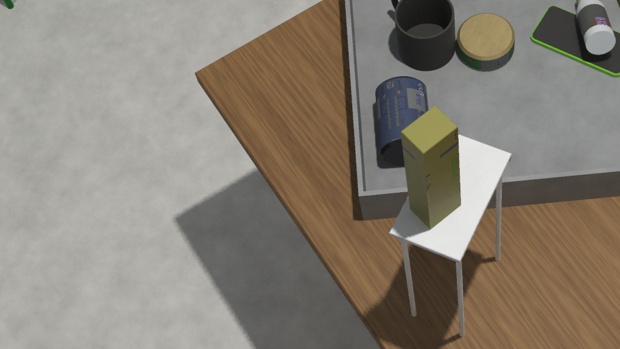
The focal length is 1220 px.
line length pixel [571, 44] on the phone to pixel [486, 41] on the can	0.4 ft
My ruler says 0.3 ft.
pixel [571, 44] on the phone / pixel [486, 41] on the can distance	0.3 ft
